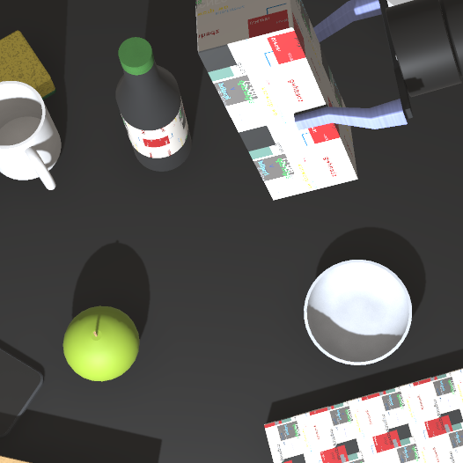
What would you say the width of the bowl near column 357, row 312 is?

about 10.6 cm

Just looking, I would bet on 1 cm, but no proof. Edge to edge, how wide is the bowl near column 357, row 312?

about 10.6 cm

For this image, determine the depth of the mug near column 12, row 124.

about 151.8 cm

